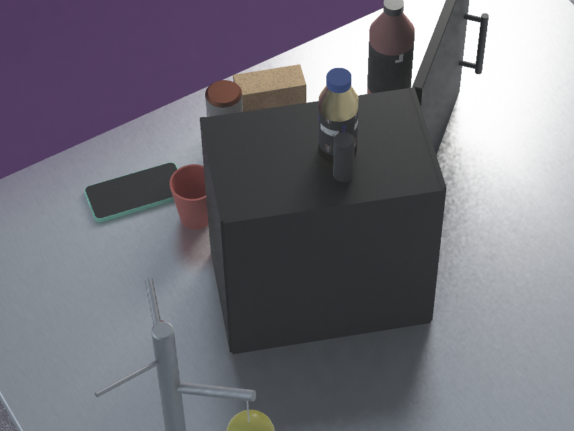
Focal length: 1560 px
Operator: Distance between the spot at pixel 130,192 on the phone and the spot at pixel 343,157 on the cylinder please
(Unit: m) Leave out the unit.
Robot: 0.49
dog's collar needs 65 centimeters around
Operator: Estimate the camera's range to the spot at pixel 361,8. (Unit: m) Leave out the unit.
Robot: 2.97
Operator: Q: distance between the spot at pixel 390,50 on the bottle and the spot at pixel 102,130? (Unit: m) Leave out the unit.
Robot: 0.7
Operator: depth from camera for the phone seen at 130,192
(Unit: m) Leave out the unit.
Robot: 2.29
